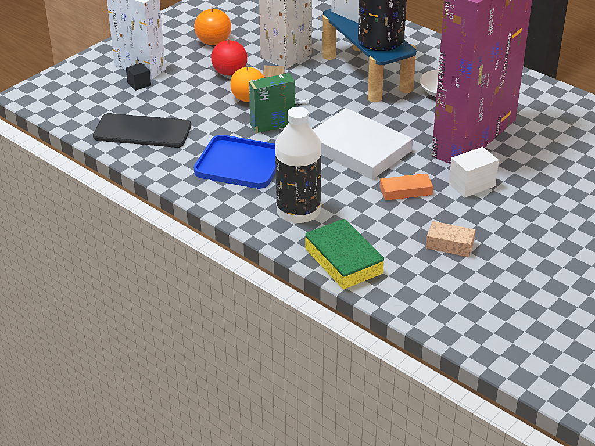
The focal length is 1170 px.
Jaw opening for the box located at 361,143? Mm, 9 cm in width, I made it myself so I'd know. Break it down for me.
True size ~ 9.0 cm (given)
Answer: 9.0 cm
